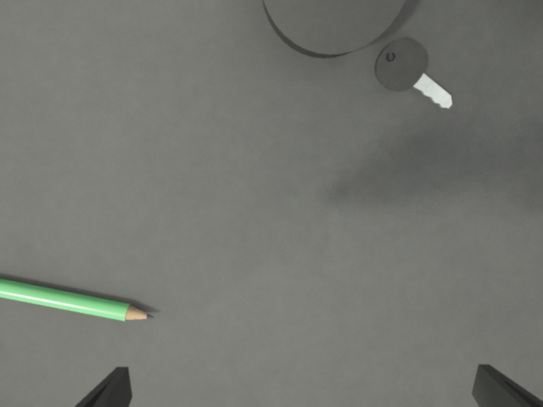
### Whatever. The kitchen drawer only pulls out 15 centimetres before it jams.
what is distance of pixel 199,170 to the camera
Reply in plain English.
16.3 centimetres, roughly.

